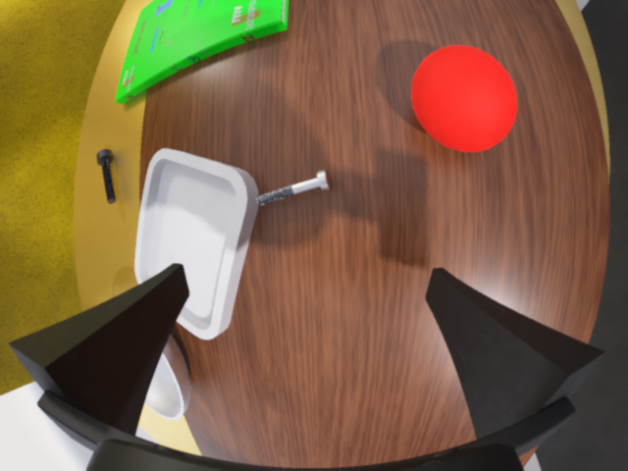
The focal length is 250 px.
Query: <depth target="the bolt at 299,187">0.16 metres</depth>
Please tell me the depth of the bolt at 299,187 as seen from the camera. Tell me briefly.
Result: 0.16 metres, going by the figure you gave.
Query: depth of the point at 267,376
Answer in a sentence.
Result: That's 0.2 metres.
